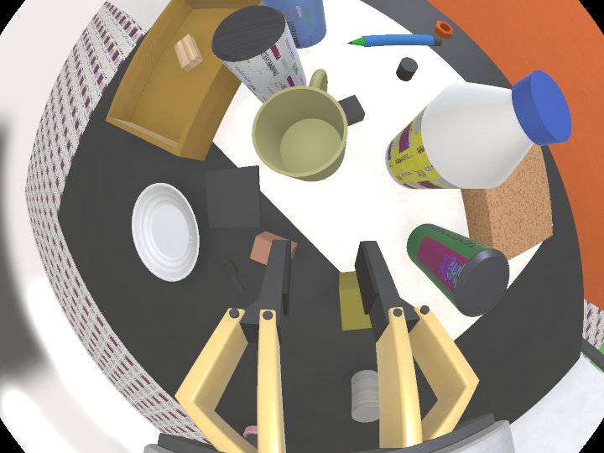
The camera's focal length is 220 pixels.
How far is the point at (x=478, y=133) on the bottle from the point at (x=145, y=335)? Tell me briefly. Approximately 58.5 cm.
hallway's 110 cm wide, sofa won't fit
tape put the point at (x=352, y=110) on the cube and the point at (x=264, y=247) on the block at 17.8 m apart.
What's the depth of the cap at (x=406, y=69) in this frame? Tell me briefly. Depth: 19.1 cm.
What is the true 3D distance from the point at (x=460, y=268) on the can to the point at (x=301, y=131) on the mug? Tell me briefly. Around 21.4 cm.
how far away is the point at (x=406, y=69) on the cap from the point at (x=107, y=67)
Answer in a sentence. They're about 265.3 cm apart.
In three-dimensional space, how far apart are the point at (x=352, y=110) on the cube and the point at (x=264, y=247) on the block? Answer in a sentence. That 17.8 m doesn't fit this picture. I'd estimate 17.8 cm.
